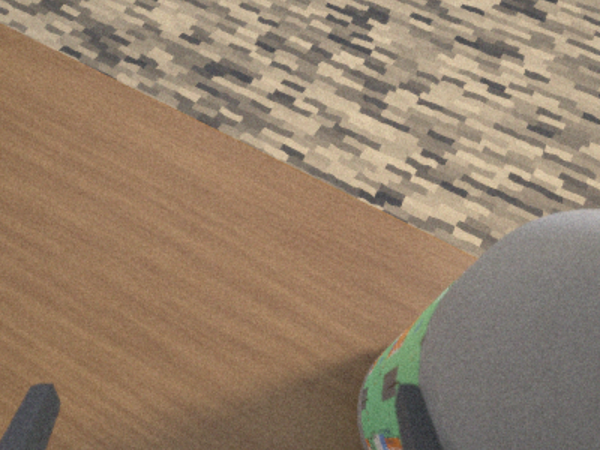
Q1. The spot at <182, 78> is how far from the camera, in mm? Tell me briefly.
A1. About 1222 mm.

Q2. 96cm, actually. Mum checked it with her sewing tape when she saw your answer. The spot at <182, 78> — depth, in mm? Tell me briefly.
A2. No need to estimate: it's 960 mm.

